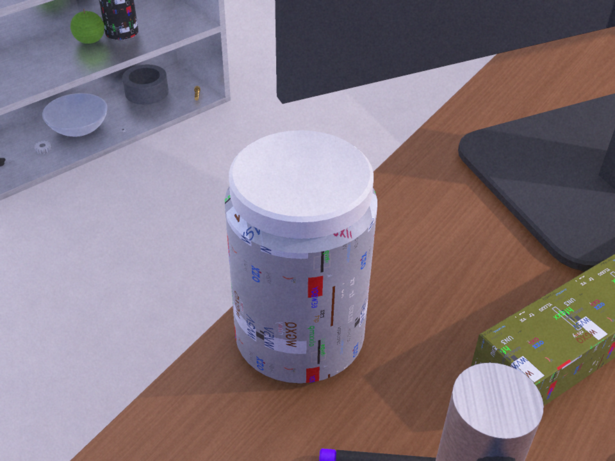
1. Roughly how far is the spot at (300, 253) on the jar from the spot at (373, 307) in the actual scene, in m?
0.141 m
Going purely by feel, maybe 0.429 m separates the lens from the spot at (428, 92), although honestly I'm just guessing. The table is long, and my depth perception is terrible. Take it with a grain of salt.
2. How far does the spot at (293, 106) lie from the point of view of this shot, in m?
1.892 m
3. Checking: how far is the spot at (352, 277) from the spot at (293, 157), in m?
0.071 m
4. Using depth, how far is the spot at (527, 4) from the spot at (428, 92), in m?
1.517 m
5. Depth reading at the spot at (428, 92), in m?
1.947 m
